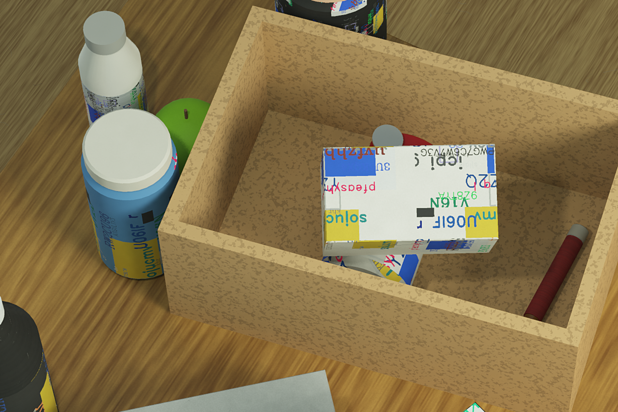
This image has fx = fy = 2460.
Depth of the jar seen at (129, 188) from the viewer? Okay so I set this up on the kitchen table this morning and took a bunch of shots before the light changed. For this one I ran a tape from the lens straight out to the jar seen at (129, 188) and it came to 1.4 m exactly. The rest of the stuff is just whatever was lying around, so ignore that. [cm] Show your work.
Depth = 140.0 cm (your figure)
There's nothing to calculate: the depth is 140.0 cm.
